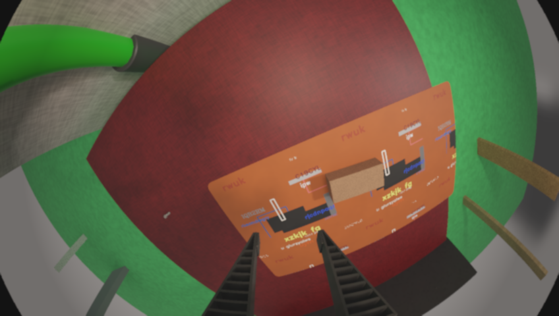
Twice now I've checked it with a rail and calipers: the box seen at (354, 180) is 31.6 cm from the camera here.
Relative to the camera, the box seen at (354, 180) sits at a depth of 31.6 cm.
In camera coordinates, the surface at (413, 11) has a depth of 69.4 cm.
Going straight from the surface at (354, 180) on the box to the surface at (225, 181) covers 23.8 cm.
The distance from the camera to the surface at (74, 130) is 27.2 cm.
